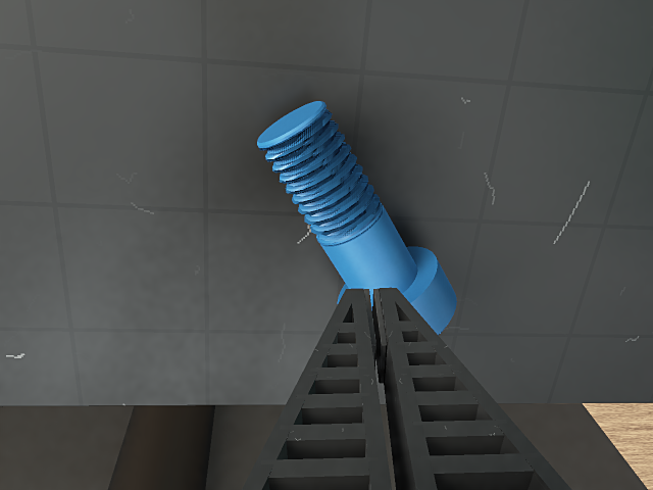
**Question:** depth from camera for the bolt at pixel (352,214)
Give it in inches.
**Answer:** 5.3

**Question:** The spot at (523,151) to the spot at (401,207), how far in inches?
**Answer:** 1.5

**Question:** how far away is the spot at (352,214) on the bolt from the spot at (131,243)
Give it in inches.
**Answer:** 2.6

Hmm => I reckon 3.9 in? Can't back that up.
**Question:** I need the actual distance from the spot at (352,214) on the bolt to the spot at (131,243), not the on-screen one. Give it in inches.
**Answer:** 2.6

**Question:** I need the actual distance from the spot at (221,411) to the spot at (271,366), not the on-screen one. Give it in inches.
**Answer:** 19.3

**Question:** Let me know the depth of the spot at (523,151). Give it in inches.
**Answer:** 6.2

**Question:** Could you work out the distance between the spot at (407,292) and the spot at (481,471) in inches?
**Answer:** 2.8

